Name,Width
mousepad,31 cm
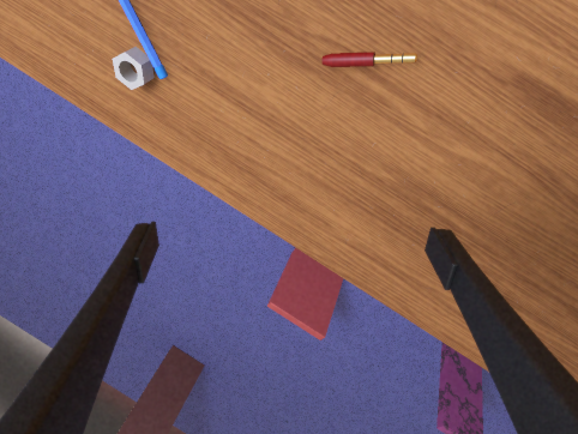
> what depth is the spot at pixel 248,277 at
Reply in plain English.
Relative to the camera, the spot at pixel 248,277 sits at a depth of 208.8 cm.
